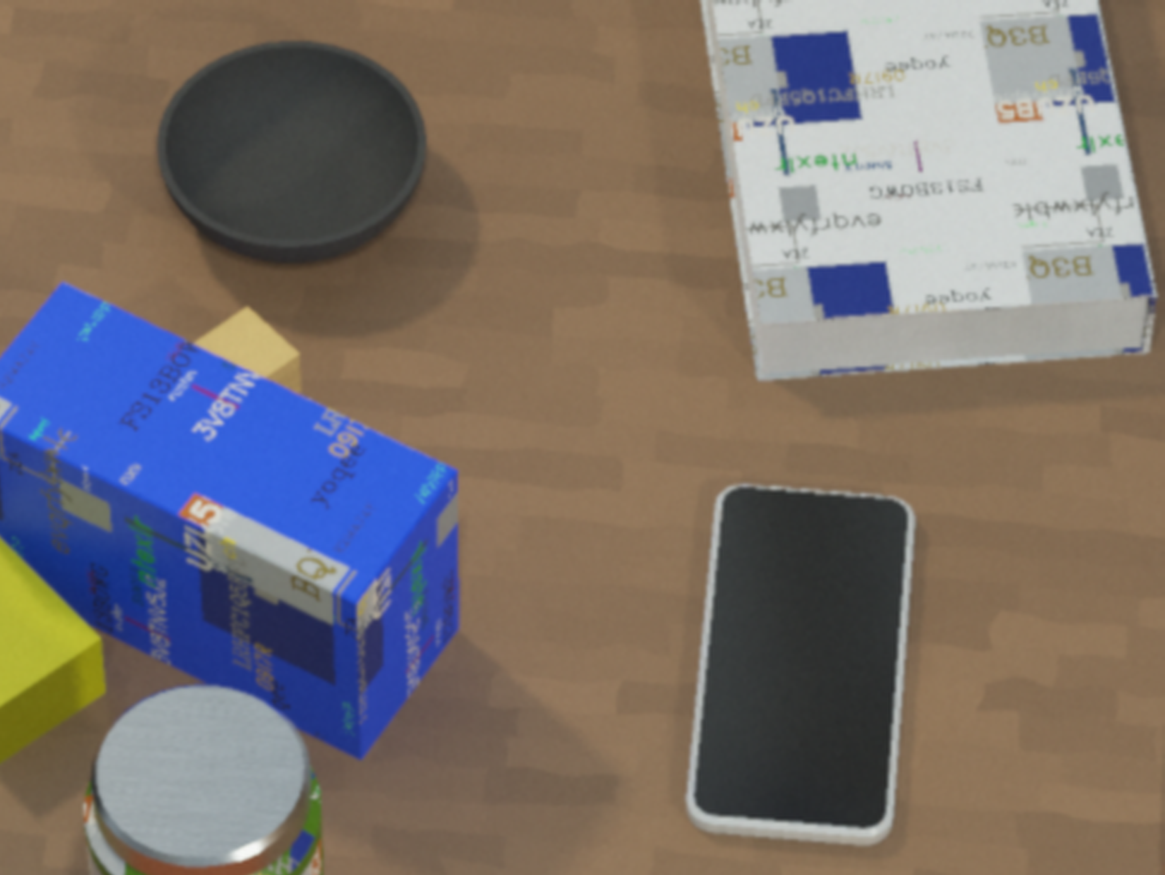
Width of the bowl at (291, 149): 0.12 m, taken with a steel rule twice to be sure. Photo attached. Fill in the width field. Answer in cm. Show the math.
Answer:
Actual size = 12.0 cm (as stated)
Answer: 12.0 cm
